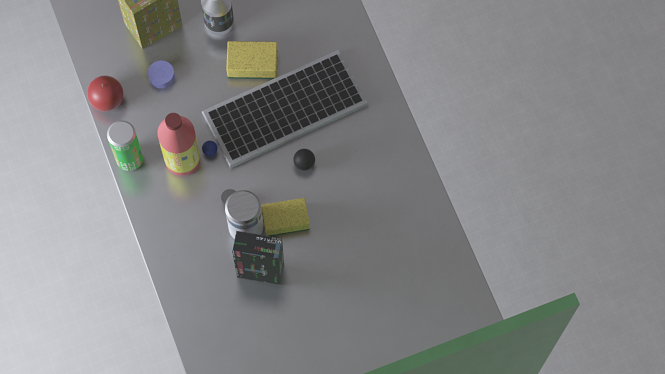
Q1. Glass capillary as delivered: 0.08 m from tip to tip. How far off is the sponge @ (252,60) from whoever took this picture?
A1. 2.91 m

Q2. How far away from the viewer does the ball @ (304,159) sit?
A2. 2.84 m

